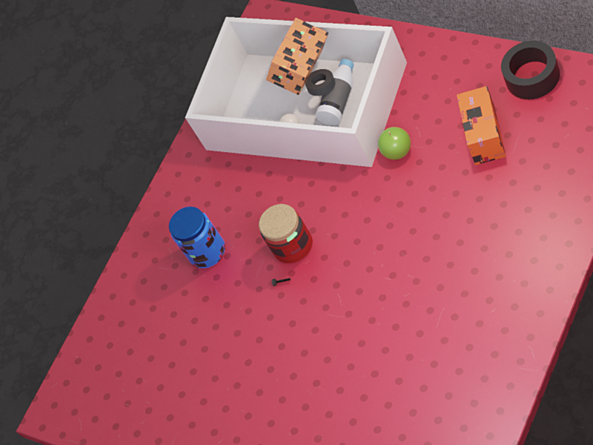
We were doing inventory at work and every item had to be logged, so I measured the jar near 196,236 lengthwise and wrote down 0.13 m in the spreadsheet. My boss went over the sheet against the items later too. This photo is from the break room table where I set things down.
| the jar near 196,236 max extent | 0.13 m |
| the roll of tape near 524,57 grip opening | 0.1 m |
